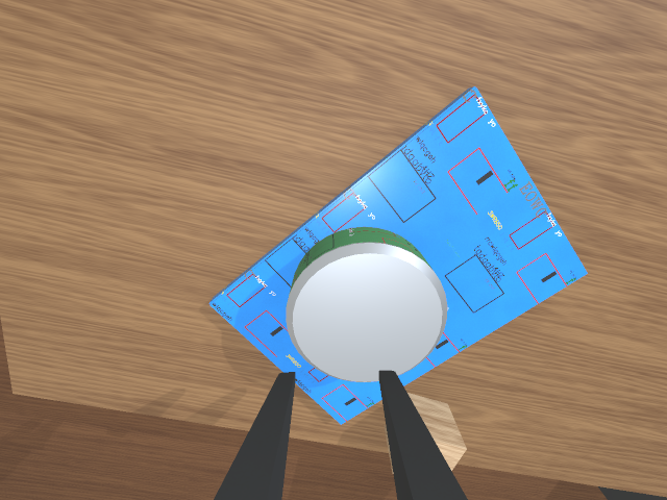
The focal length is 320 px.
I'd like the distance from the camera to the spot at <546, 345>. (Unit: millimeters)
It's roughly 224 mm from the lens.
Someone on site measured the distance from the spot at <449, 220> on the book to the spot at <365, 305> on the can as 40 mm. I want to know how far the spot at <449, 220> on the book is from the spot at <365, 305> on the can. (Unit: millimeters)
You said it's 40 mm.
